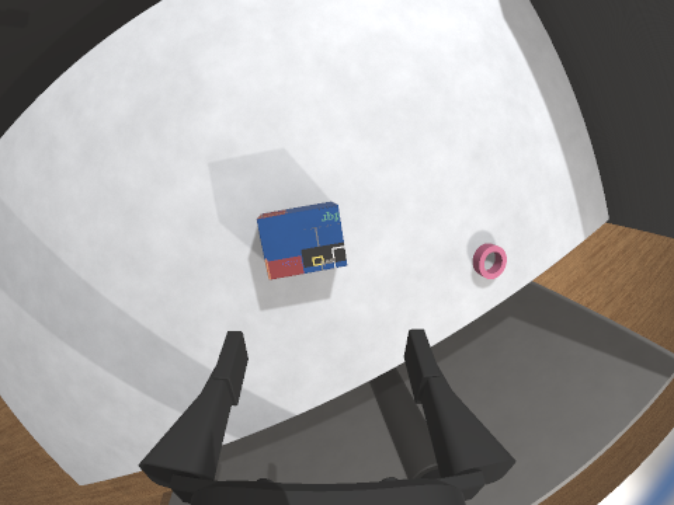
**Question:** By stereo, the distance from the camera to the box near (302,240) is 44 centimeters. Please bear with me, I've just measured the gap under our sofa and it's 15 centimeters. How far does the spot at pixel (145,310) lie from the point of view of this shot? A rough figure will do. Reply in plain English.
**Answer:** 50 centimeters.

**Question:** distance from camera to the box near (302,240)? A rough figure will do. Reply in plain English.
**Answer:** It's 44 centimeters, as stated.

